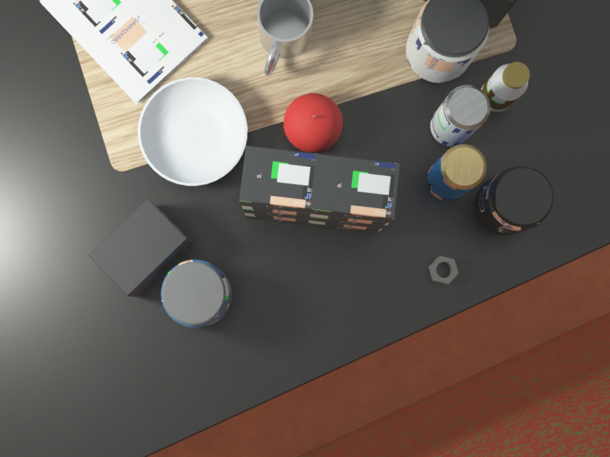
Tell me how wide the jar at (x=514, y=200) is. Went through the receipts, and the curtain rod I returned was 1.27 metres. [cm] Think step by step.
Distance ≈ 125.1 cm
Opposite edges: (503, 170), (524, 230)
Size in pixels = sqrt((524 - 503)^2 + (230 - 170)^2) = 64 px
Focal length ≈ 1070 px
Physical size = distance * size in pixels / focal length = 125.1 * 64 / 1070 = 7.5 cm
